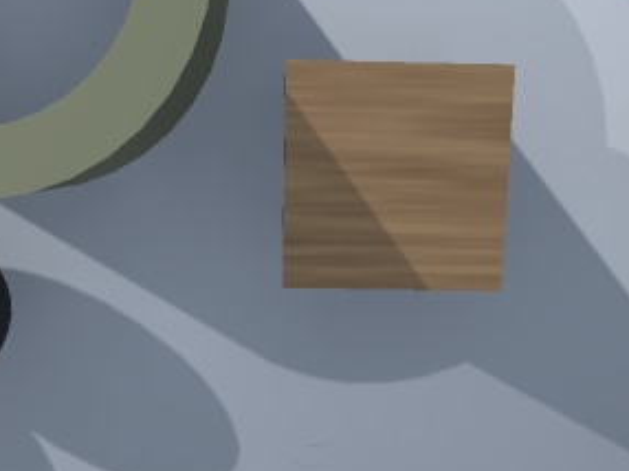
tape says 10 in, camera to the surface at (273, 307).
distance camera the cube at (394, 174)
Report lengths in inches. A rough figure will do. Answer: 8 in.
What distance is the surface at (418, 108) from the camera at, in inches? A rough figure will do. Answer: 8 in.
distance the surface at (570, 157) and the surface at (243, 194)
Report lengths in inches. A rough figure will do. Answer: 4 in.
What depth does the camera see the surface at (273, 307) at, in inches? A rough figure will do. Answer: 10 in.
